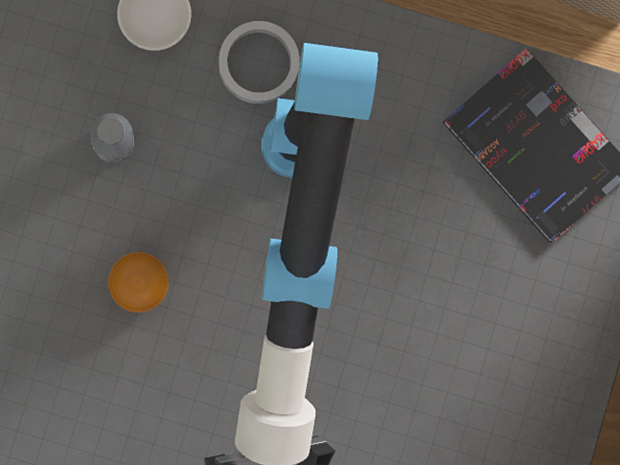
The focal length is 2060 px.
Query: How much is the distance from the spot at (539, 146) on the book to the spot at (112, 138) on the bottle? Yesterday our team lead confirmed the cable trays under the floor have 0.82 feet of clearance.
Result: approx. 1.7 feet
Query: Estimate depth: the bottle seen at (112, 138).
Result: approx. 7.7 feet
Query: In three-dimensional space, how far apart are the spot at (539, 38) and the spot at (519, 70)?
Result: approx. 2.6 feet
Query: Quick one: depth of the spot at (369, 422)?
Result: approx. 8 feet
